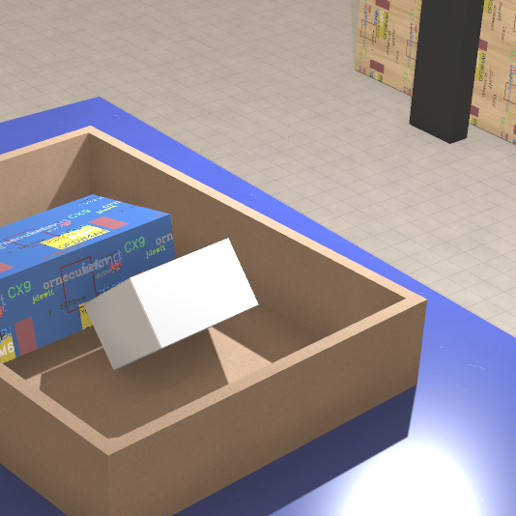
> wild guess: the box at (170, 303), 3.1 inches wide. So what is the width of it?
Around 2.2 inches.
